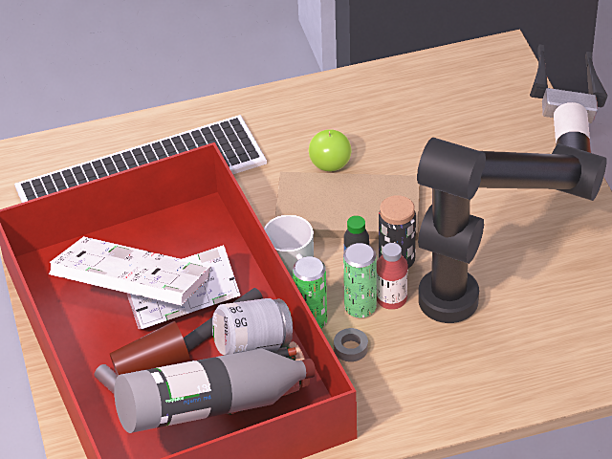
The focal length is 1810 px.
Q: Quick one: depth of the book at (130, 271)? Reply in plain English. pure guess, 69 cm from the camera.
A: The distance between the lens and the book at (130, 271) is 291 cm.
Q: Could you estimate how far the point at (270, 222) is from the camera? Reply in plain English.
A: The depth of the point at (270, 222) is 305 cm.
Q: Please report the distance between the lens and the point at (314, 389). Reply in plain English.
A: Measured from the camera, the point at (314, 389) is 290 cm away.
